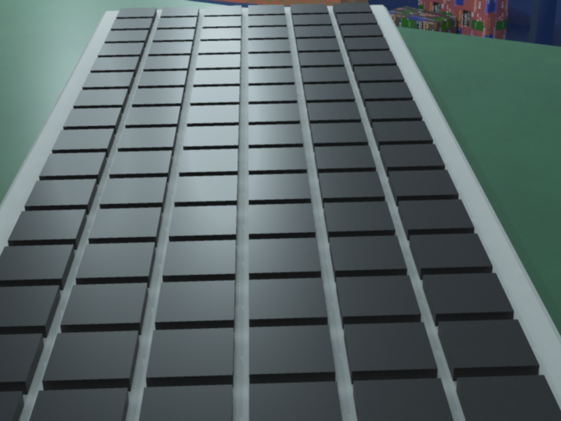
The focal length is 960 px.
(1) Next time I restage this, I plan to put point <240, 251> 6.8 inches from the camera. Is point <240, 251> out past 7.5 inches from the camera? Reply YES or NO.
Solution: YES
